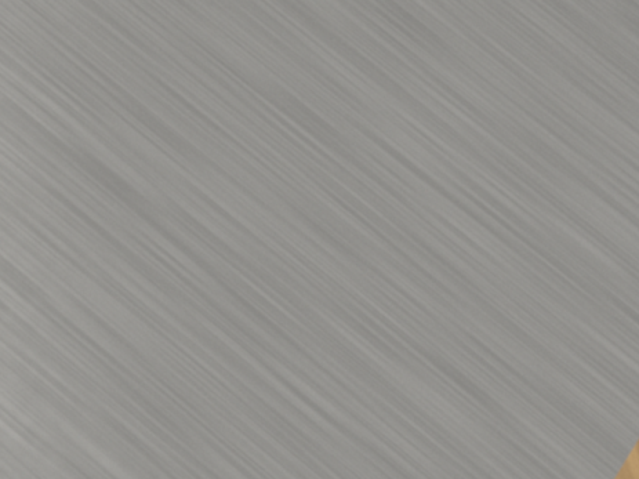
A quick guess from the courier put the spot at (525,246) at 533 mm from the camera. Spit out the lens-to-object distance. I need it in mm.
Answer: Estimated at 422 millimeters.
